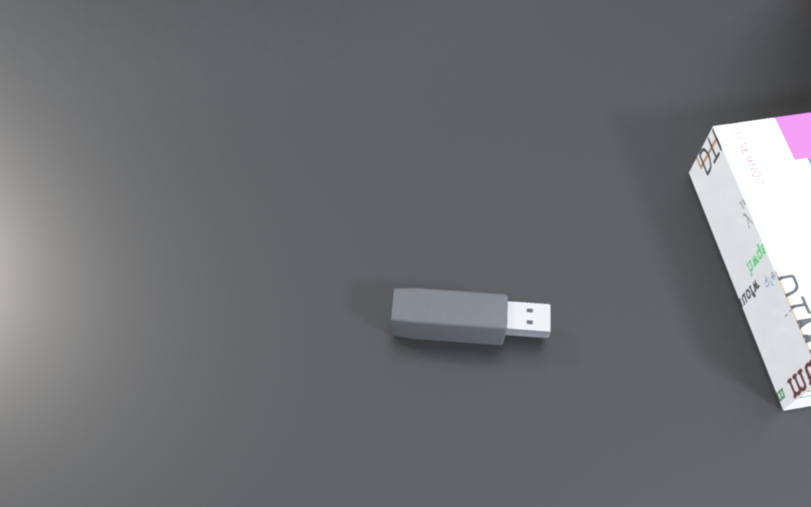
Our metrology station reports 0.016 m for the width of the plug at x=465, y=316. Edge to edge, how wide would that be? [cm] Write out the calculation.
True size = 1.6 cm (from the question)
No estimate is needed, so the answer is 1.6 cm.
